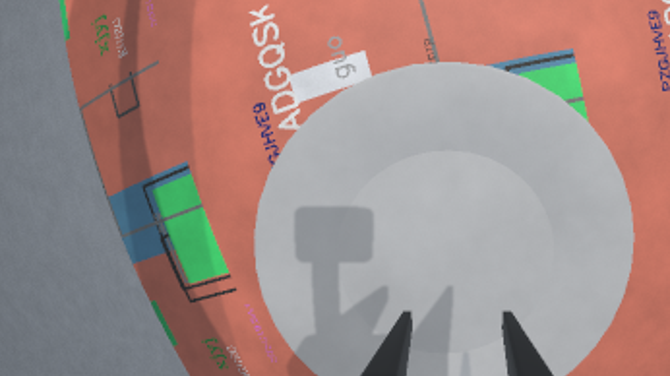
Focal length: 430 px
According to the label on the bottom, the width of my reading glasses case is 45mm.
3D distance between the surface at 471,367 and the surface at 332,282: 126mm
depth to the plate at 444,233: 282mm
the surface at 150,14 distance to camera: 295mm
